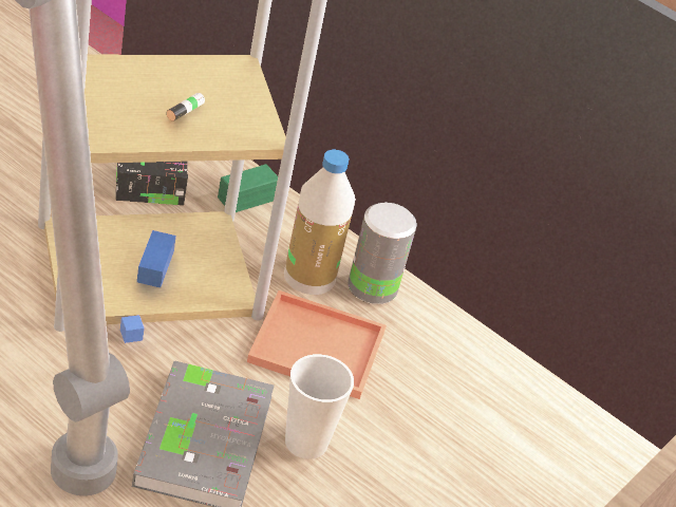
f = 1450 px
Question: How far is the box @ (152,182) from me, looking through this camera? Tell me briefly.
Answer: About 1.9 meters.

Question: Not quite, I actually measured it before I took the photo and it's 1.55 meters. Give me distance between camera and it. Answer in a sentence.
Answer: No need to estimate: it's 1.55 meters.

